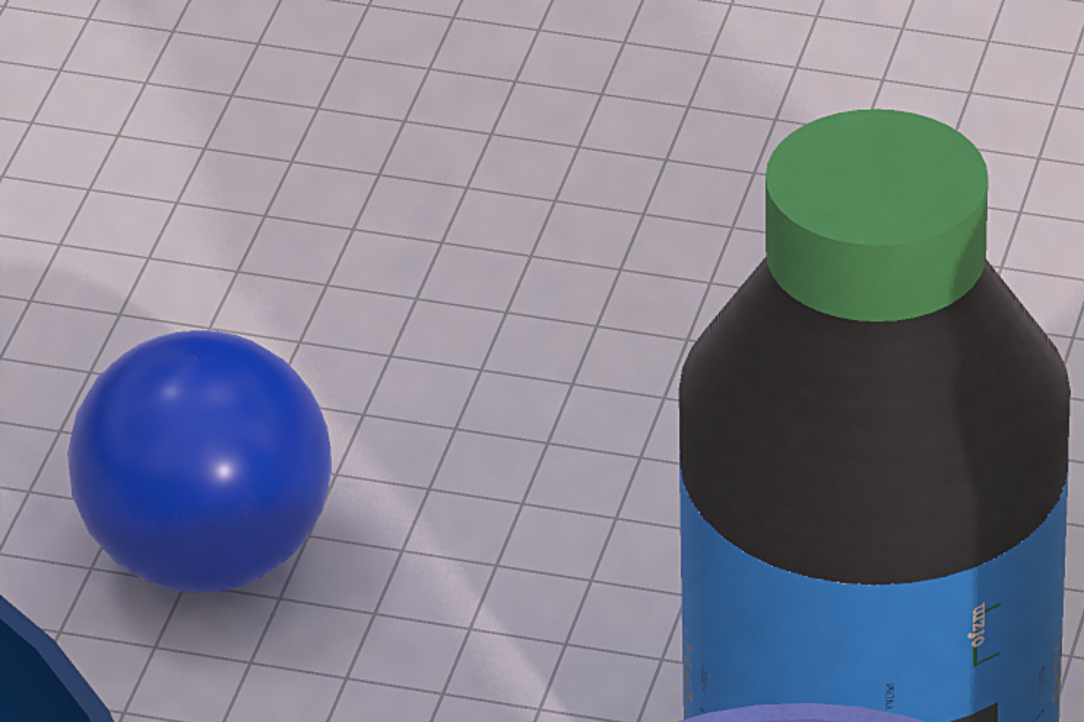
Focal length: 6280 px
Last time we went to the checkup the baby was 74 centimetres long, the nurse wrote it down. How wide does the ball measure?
3.9 centimetres
